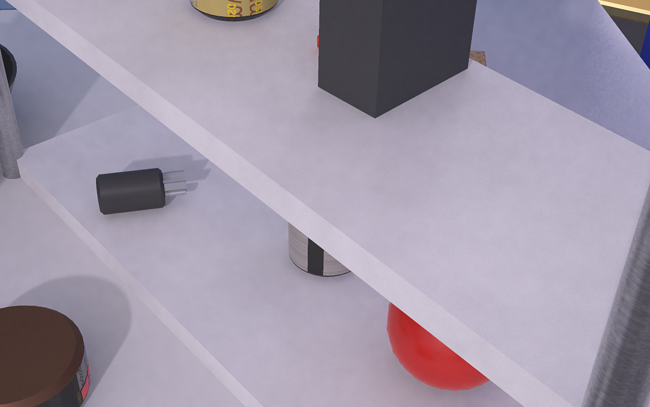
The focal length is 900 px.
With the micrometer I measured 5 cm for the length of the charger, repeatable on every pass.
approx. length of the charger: 5 cm.
